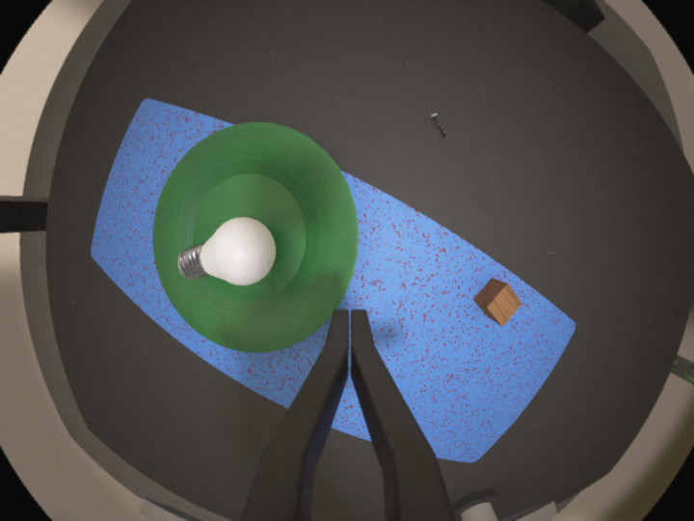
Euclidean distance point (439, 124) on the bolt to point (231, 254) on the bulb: 194 mm
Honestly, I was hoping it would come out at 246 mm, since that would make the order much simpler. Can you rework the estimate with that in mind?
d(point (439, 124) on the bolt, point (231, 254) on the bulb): 194 mm
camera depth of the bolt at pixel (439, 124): 179 mm
